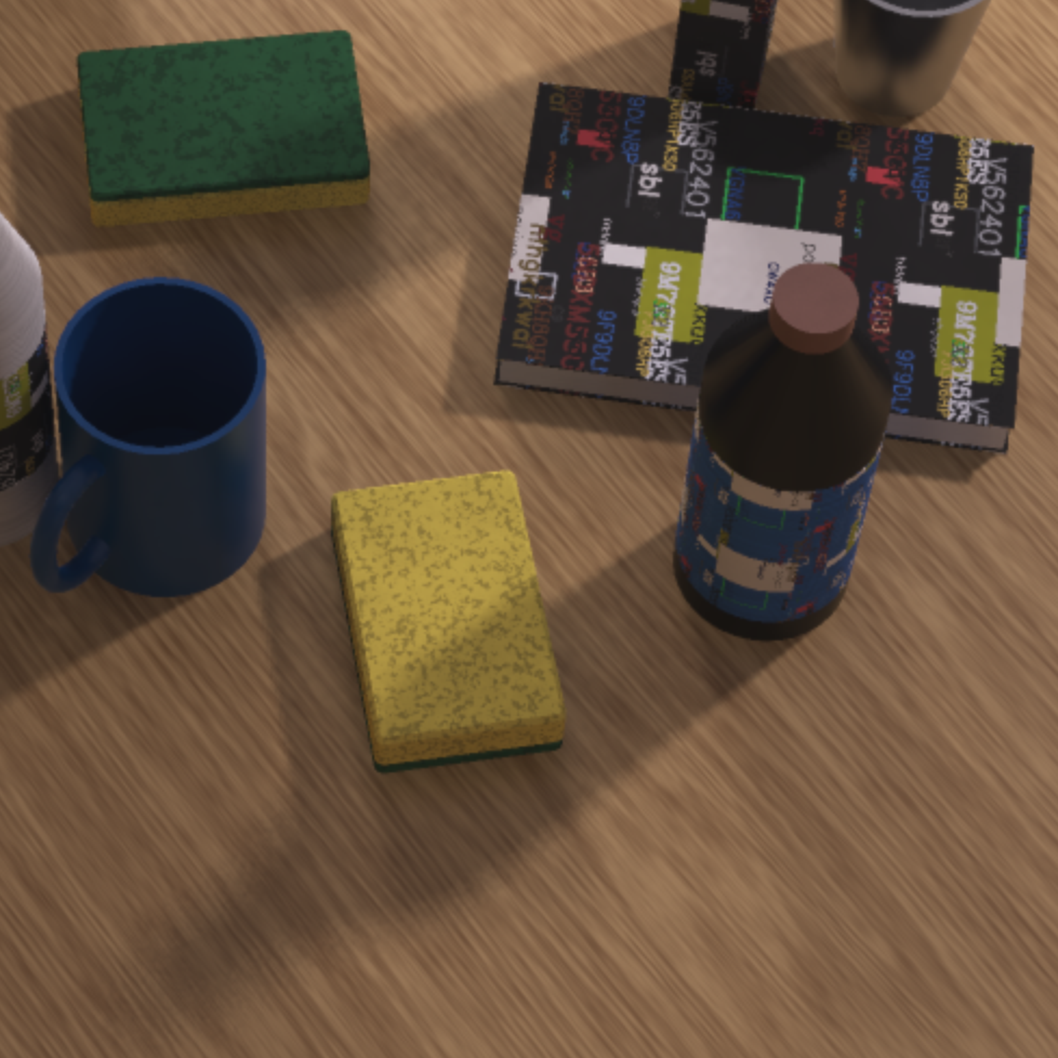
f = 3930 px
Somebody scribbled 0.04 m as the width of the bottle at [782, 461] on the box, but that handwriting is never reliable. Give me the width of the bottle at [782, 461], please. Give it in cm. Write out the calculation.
Depth: about 141.6 cm
Edges: (693, 433), (875, 469)
Size in the image = sqrt((875 - 693)^2 + (469 - 433)^2) = 186 px
Actual size = depth * size in the image / focal length = 141.6 * 186 / 3930 = 6.7 cm
